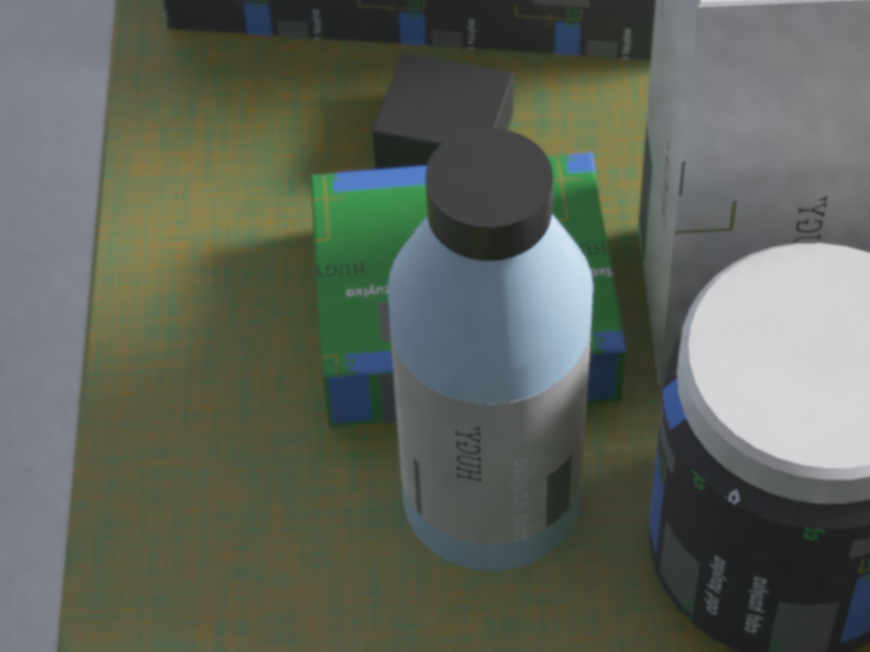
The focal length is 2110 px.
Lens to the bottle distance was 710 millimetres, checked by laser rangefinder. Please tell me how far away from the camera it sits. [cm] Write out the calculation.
Depth ≈ 71.0 cm (from the question)
So the depth is 71.0 cm.
